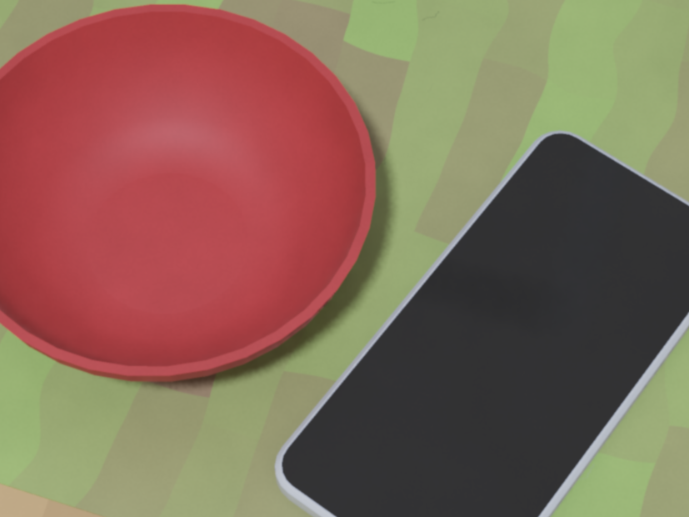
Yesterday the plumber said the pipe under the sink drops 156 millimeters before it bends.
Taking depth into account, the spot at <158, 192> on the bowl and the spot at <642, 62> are 173 millimeters apart.
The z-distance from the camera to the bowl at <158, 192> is 597 millimeters.
